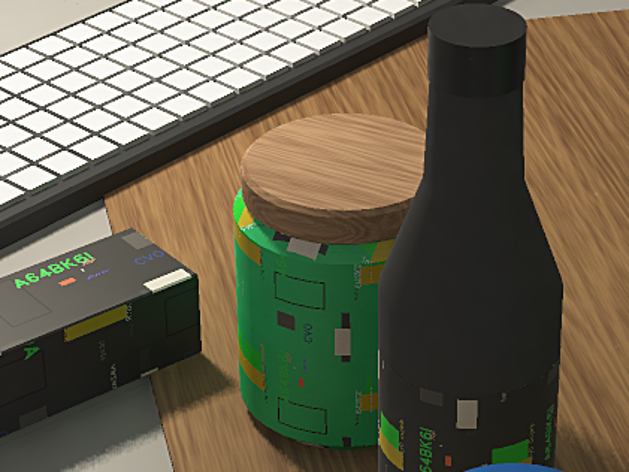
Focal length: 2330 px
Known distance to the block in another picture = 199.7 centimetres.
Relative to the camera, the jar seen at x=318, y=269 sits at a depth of 86.1 centimetres.
